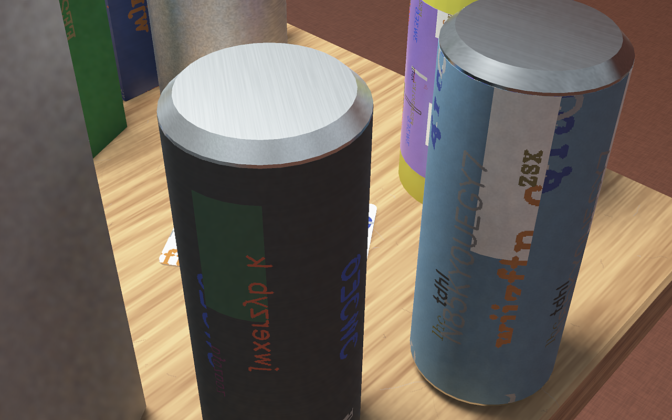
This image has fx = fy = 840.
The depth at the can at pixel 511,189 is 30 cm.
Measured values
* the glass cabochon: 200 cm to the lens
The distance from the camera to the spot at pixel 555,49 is 28.5 cm.
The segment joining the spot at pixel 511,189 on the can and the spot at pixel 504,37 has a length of 5.3 cm.
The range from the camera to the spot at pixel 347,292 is 29.2 cm.
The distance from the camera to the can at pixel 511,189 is 30 cm.
